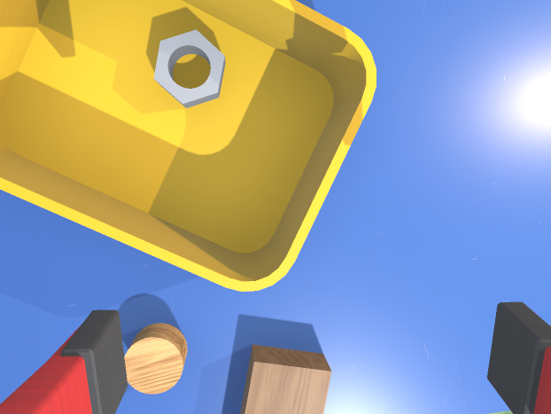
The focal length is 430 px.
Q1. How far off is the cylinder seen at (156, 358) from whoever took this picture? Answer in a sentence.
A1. In camera coordinates, the cylinder seen at (156, 358) has a depth of 22.8 cm.

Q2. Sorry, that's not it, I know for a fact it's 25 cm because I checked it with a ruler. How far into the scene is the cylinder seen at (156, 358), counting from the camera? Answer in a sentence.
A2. The distance between the lens and the cylinder seen at (156, 358) is 25 cm.

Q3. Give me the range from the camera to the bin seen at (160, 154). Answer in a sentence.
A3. The z-distance from the camera to the bin seen at (160, 154) is 25.8 cm.

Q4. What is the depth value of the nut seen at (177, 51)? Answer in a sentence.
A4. The nut seen at (177, 51) is at a depth of 24.1 cm.

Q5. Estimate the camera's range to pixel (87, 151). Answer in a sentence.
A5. The z-distance from the camera to pixel (87, 151) is 25.4 cm.

